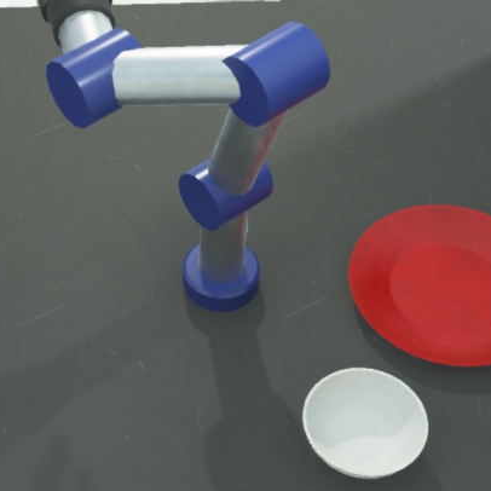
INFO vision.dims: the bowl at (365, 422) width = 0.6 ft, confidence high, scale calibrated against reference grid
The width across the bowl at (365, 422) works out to 0.6 ft.
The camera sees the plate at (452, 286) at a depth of 6.3 ft.
